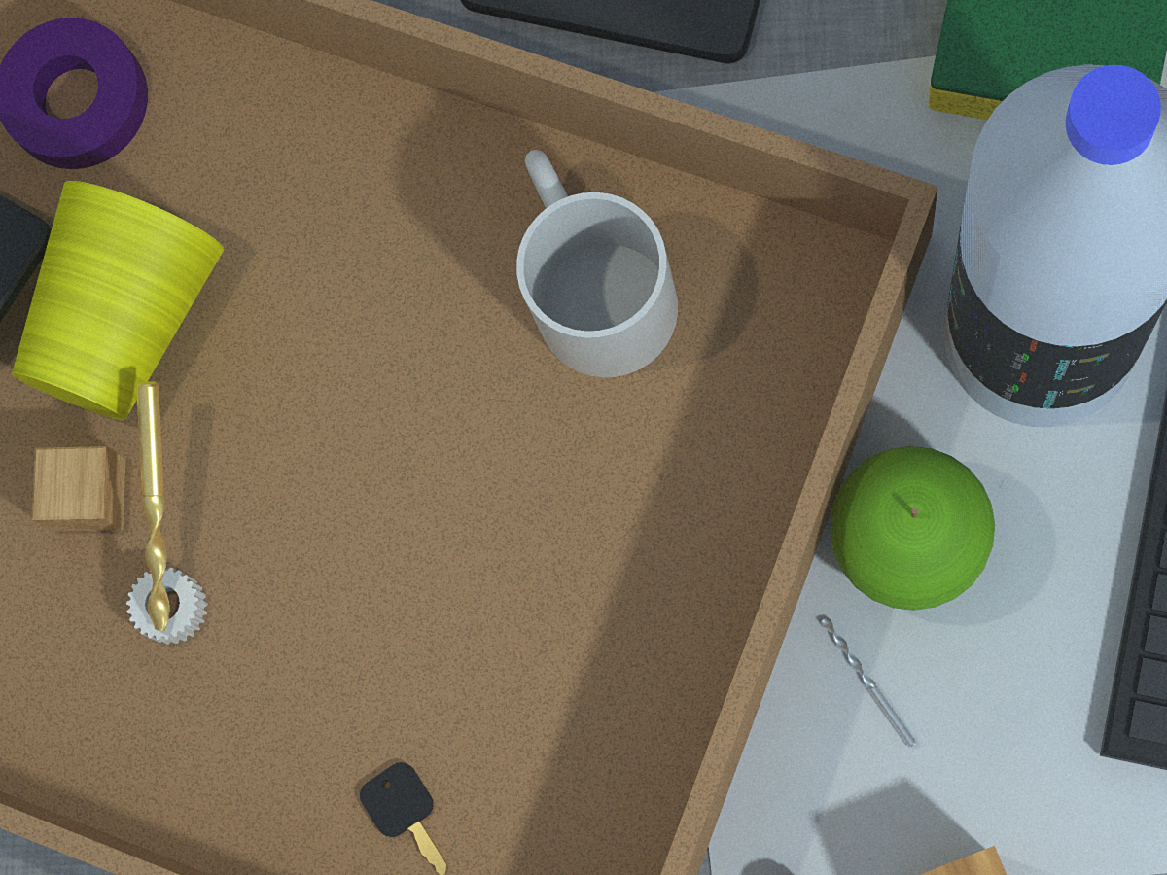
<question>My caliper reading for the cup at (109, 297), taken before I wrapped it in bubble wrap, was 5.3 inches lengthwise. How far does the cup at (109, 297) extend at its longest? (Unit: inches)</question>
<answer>5.3 inches</answer>
